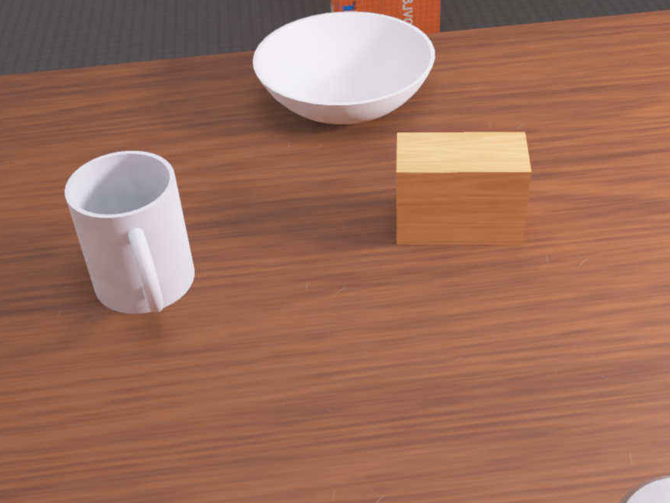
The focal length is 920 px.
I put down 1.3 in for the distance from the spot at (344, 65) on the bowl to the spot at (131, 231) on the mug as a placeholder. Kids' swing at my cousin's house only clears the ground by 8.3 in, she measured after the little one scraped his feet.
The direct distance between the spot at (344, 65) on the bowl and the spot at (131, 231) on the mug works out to 13.6 in.
